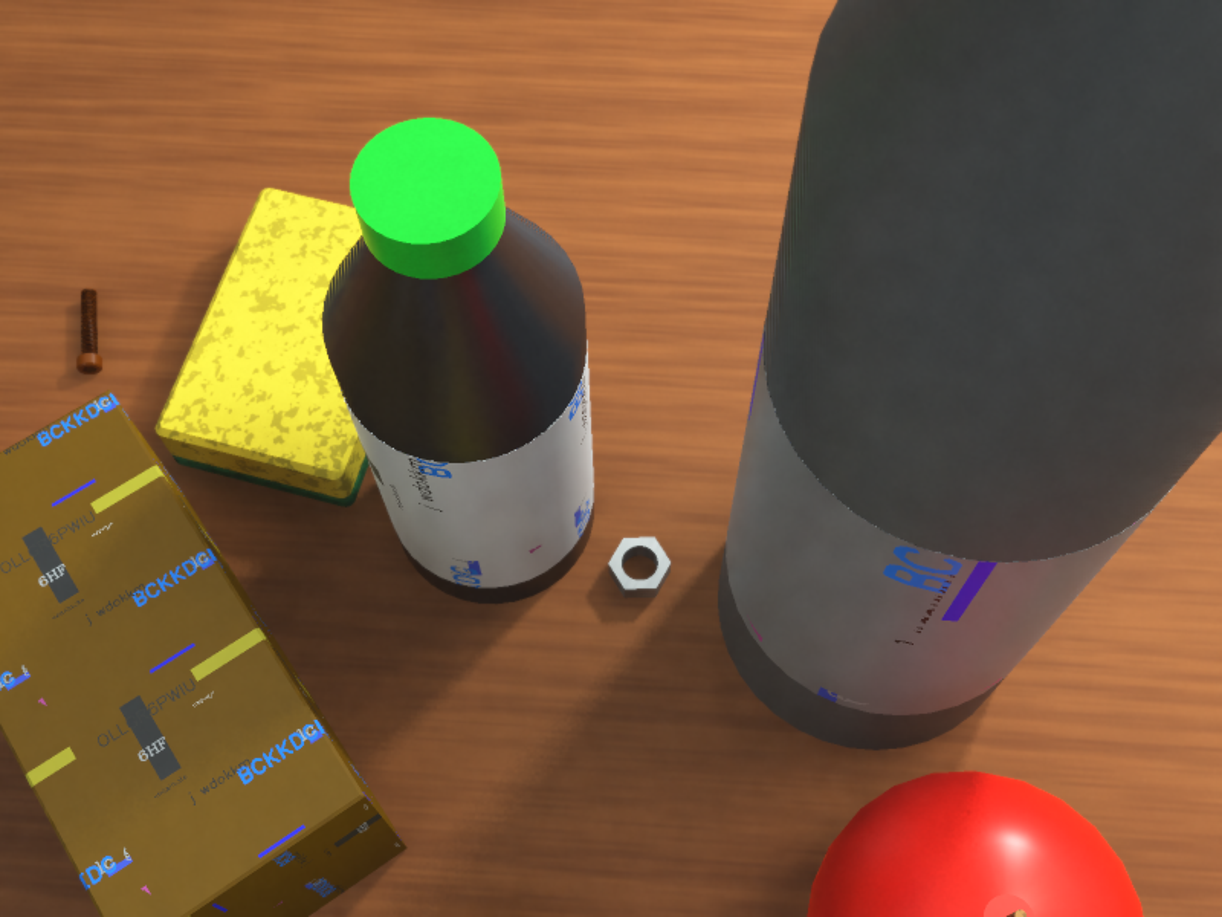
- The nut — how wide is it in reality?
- 18 mm
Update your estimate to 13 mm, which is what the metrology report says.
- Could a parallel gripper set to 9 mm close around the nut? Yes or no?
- no
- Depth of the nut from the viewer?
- 314 mm
